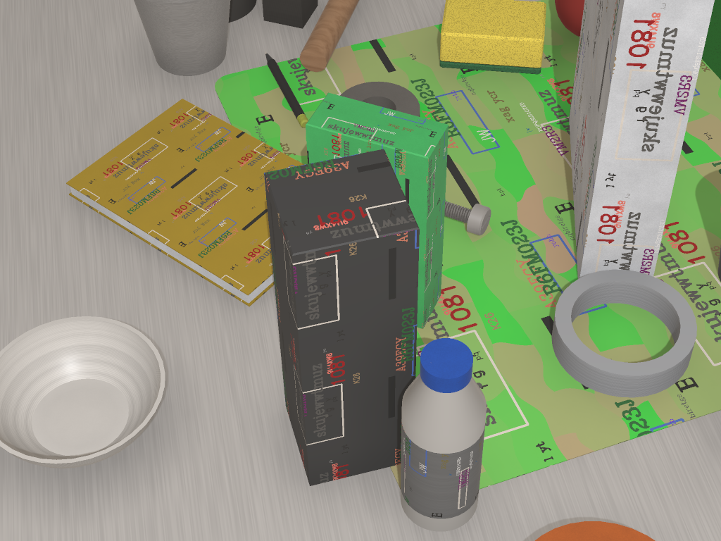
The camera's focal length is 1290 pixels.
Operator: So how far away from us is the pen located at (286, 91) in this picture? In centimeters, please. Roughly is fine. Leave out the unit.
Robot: 111
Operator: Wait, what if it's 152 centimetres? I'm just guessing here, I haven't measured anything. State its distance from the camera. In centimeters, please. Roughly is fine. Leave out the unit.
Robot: 111
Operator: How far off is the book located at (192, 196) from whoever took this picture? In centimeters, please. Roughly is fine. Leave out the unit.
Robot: 102
